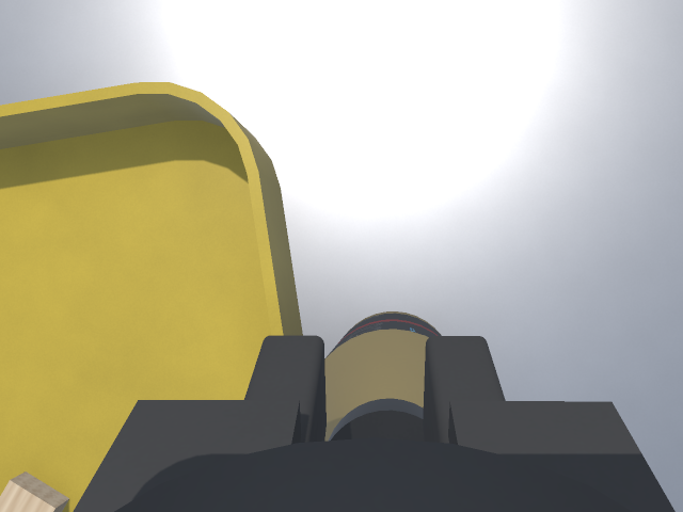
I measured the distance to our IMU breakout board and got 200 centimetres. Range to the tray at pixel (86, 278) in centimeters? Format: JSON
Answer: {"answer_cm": 29.8}
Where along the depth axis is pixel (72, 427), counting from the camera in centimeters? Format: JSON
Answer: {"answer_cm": 29.7}
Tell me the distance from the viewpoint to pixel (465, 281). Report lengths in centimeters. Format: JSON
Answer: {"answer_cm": 28.7}
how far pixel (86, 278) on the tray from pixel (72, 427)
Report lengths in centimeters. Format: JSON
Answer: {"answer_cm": 6.6}
